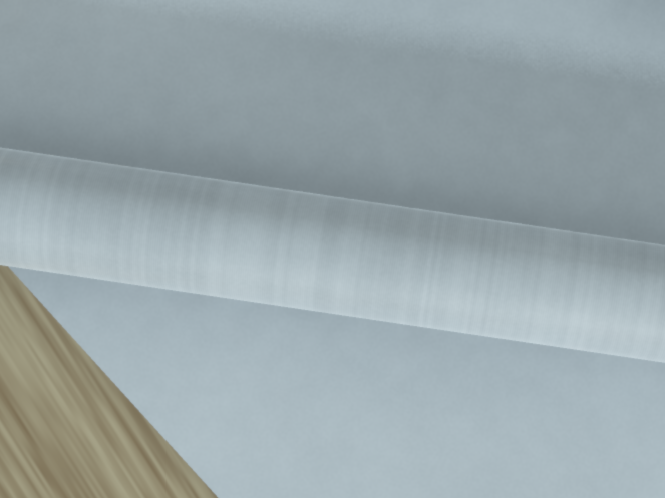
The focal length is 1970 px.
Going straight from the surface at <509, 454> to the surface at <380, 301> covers 48 mm.
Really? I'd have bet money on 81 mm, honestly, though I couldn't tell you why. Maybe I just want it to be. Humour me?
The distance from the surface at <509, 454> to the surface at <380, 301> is 48 mm.
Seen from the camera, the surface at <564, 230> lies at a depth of 422 mm.
